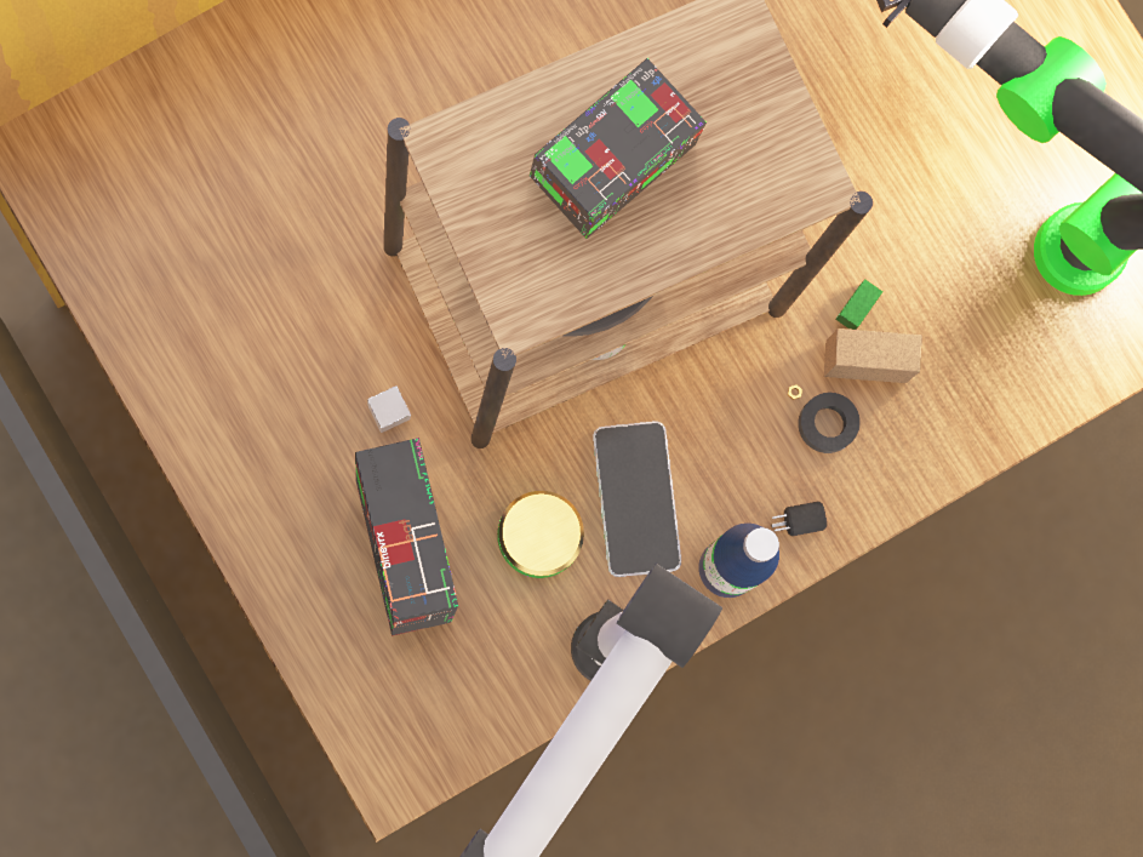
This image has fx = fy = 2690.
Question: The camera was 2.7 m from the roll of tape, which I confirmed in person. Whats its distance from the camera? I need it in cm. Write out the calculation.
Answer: Depth = 270.0 cm (from the question)
No estimate is needed, so the answer is 270.0 cm.
